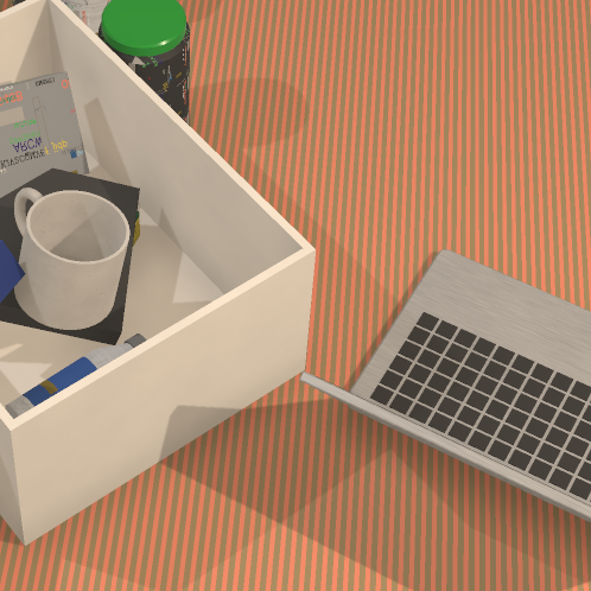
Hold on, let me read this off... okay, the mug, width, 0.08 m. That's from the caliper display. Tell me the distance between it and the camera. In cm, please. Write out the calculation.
Actual size: about 8.0 cm (your figure)
Endpoints: (19, 258), (124, 258)
Size in the image = 124 - 19 = 105 px
Focal length: about 1740 px
Depth = focal length * actual size / size in the image = 1740 * 8.0 / 105 = 132.6 cm
